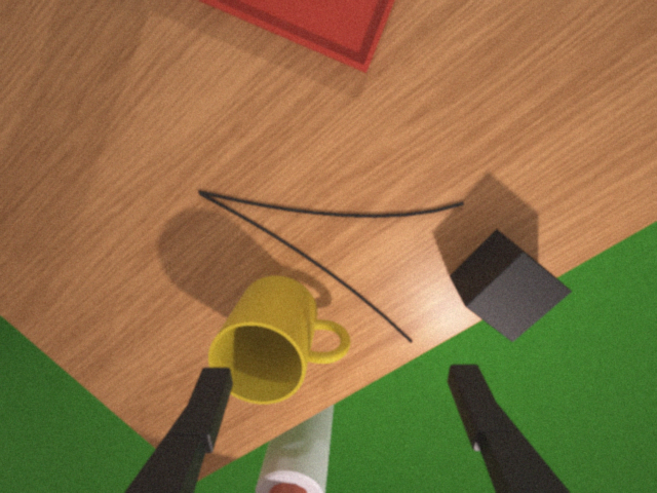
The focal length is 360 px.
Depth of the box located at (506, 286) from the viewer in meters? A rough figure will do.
0.3 m
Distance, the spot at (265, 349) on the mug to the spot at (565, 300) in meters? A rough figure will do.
1.16 m
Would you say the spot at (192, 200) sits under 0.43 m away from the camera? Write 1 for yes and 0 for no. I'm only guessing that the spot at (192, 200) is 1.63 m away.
1
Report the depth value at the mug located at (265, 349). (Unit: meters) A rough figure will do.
0.39 m
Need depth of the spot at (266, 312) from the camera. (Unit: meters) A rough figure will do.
0.31 m
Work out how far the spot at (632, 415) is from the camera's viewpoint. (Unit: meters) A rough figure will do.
1.31 m
